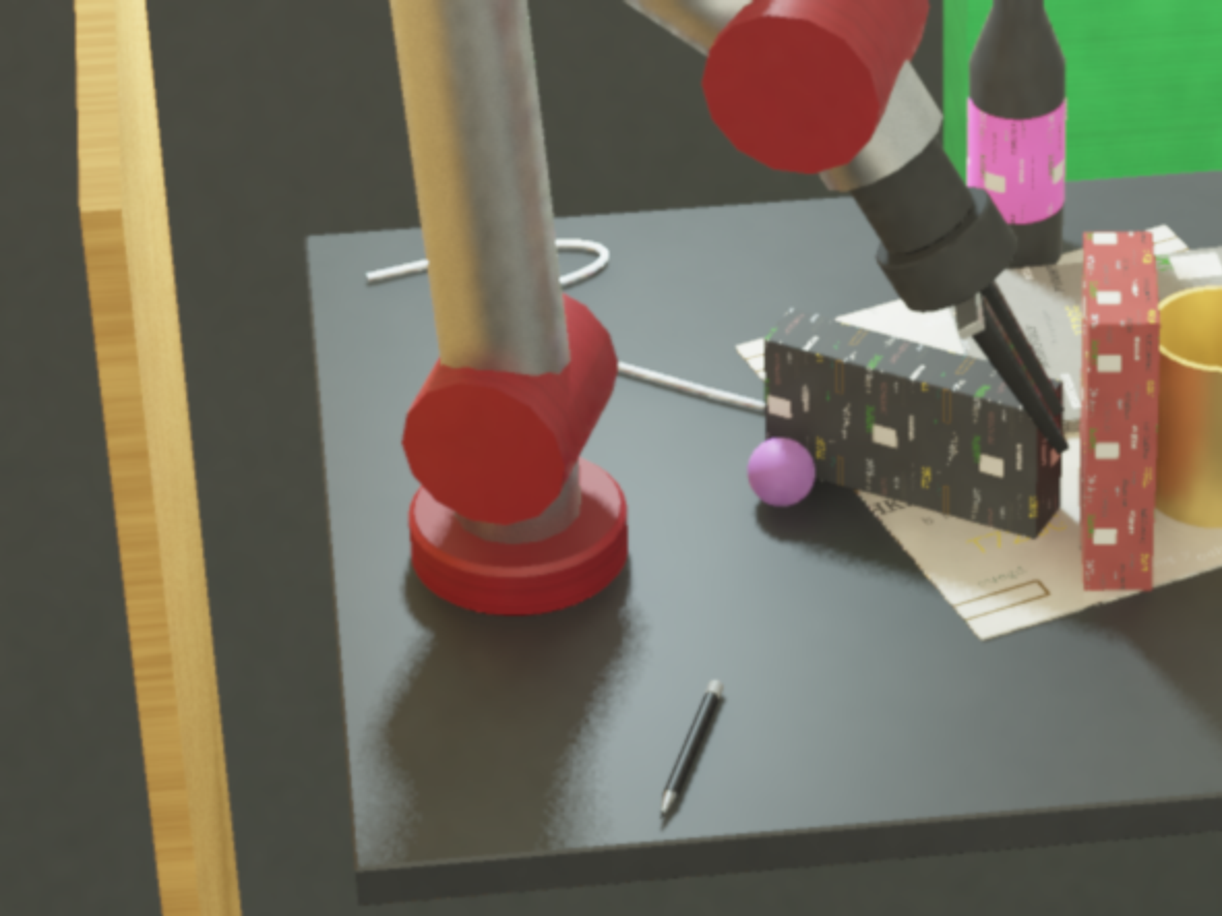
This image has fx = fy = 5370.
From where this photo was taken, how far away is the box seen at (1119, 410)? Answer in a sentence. I'd say 3.04 m.
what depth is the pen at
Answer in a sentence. The depth is 2.99 m.
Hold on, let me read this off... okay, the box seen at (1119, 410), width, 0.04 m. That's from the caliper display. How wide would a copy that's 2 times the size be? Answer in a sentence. Going by the figure you gave, it's 0.08 m.
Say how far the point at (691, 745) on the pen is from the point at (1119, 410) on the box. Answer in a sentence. I get 0.28 m.
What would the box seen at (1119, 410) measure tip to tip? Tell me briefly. 0.19 m end to end.
